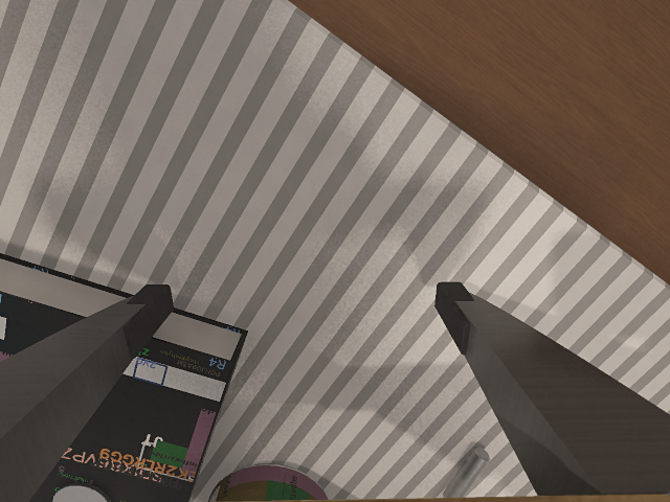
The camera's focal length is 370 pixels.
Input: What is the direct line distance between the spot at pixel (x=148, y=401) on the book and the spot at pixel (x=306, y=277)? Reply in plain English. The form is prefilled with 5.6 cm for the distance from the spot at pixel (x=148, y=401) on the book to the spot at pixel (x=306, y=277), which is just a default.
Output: In the real scene, the spot at pixel (x=148, y=401) on the book and the spot at pixel (x=306, y=277) are separated by 8.2 cm, point to point.
